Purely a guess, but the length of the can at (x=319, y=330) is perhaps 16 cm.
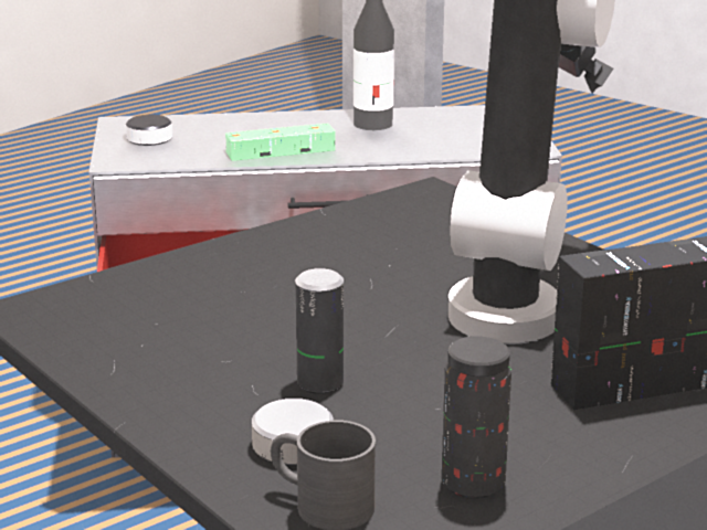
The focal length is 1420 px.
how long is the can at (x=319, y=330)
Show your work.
Distance ≈ 157.9 cm
Opposite edges: (319, 268), (319, 393)
Size in the image = 393 − 268 = 125 px
Actual size = distance × size in the image / focal length = 157.9 × 125 / 1420 = 13.9 cm
